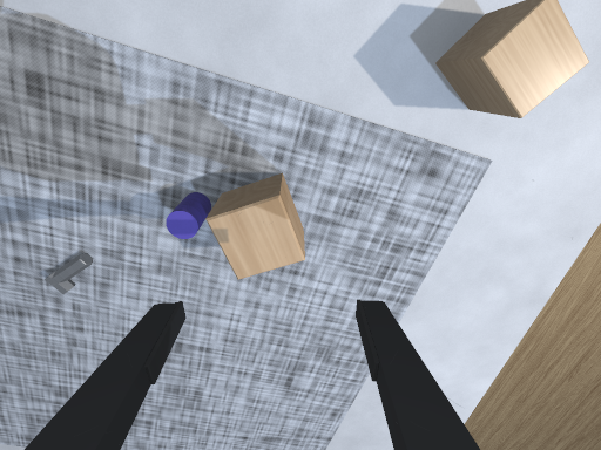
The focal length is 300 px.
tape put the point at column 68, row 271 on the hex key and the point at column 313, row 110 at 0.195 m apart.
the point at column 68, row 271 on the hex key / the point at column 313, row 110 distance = 0.195 m.
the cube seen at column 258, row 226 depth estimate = 0.154 m.
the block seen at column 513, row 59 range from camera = 0.121 m.
